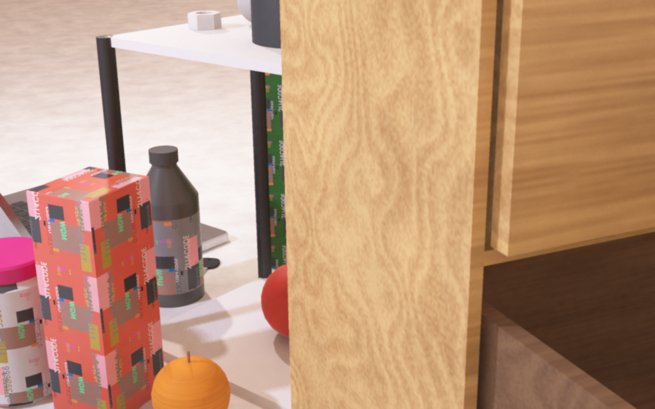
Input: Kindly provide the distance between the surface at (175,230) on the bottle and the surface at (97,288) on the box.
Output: 230 millimeters
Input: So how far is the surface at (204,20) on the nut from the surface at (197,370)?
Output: 306 millimeters
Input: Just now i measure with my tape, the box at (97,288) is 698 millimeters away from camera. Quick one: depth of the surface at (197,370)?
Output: 716 millimeters
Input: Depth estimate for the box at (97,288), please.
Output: 698 millimeters
